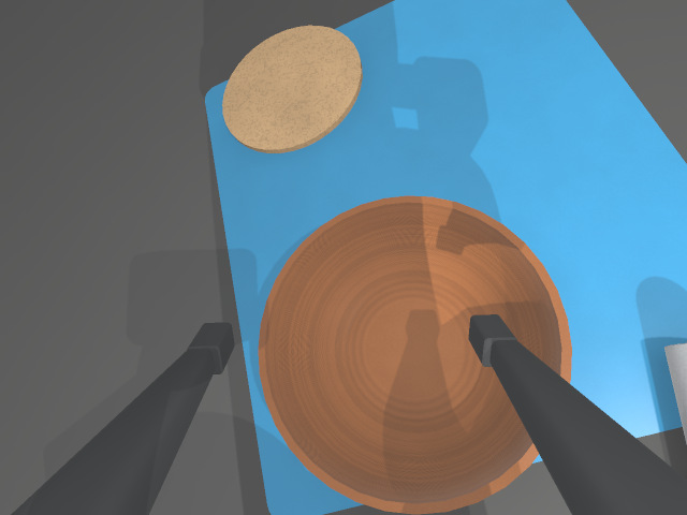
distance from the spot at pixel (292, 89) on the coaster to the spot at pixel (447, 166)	11.5 centimeters
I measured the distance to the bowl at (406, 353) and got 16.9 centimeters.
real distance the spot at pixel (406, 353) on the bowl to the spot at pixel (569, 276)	7.4 centimeters
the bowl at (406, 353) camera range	16.9 centimeters
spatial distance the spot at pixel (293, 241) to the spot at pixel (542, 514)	15.3 centimeters
